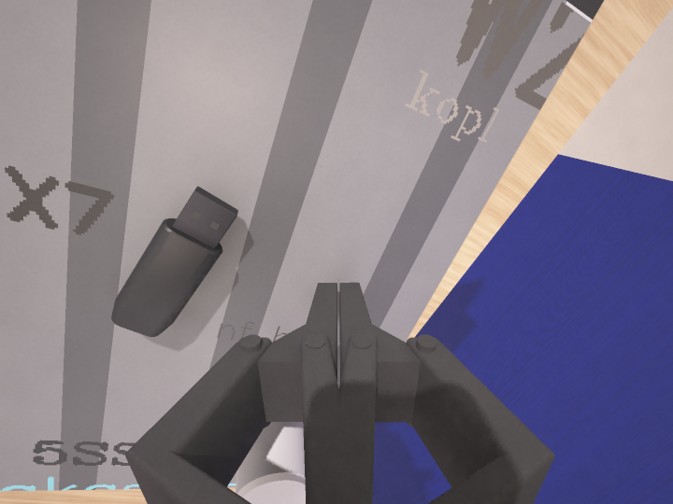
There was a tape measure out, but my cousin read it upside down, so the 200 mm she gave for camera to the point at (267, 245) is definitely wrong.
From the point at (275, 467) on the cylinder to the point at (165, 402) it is 58 mm.
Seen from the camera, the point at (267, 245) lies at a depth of 97 mm.
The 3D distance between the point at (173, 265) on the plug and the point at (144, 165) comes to 26 mm.
